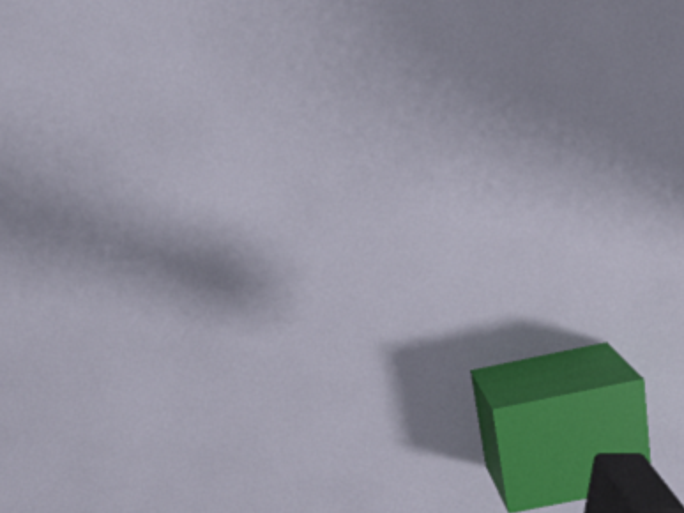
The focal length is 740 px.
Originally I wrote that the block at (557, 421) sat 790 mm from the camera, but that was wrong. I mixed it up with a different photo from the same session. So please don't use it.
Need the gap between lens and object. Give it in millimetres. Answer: The camera is 161 mm from the block at (557, 421).
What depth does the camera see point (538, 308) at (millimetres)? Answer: Close to 171 mm.
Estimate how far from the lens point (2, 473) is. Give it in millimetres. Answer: It's roughly 170 mm from the lens.
